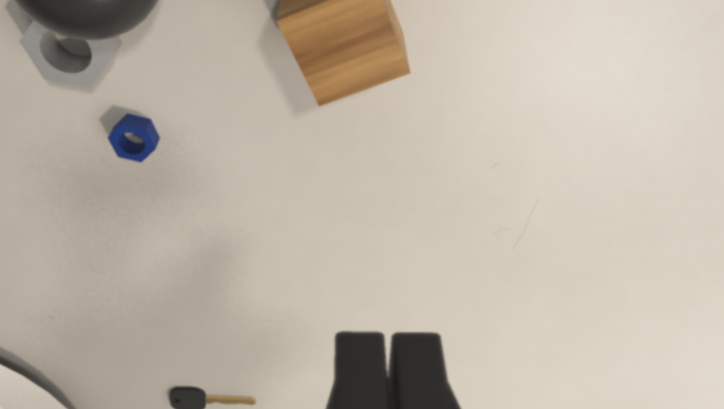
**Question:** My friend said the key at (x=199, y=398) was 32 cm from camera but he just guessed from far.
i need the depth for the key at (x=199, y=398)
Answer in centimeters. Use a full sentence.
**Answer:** The key at (x=199, y=398) sits 44 cm from the camera.

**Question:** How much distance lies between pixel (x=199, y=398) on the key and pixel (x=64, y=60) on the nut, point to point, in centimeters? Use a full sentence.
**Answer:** As the crow flies, pixel (x=199, y=398) on the key to pixel (x=64, y=60) on the nut is 25.2 cm.

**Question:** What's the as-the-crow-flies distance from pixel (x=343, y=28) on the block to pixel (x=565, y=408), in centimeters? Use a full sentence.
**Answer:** The vector from pixel (x=343, y=28) on the block to pixel (x=565, y=408) has a length of 33.8 cm.

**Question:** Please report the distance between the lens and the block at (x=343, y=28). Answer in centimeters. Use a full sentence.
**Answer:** The depth of the block at (x=343, y=28) is 24.2 cm.

